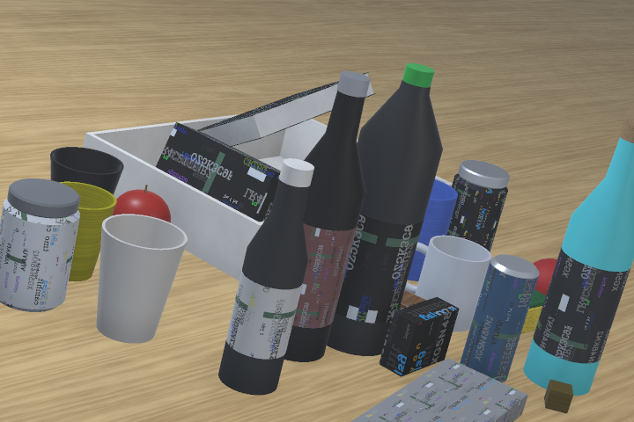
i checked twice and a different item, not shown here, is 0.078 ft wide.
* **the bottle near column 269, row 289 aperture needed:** 0.2 ft
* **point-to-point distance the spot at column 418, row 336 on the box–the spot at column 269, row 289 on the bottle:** 0.7 ft
